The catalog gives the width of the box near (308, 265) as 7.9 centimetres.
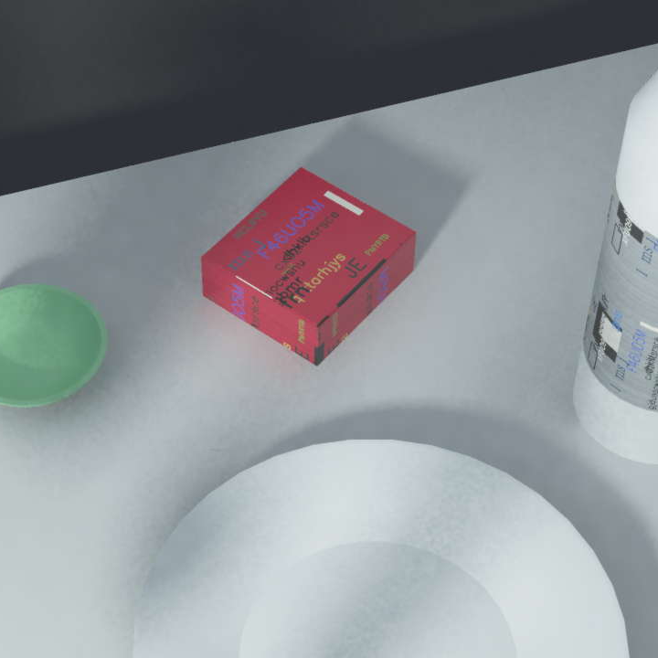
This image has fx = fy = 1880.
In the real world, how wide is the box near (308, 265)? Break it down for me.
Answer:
Physical span ≈ 7.9 cm (from the question)
So the width is 7.9 cm.
